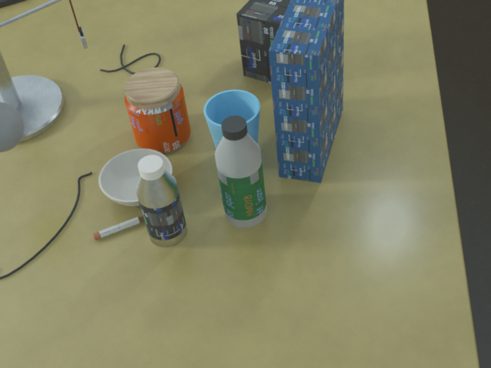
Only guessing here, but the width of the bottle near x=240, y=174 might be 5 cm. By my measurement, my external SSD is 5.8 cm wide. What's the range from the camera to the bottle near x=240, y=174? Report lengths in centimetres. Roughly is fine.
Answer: 88
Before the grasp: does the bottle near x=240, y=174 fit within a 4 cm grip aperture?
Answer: Nope.
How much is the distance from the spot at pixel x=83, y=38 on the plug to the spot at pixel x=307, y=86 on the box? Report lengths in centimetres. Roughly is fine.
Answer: 40
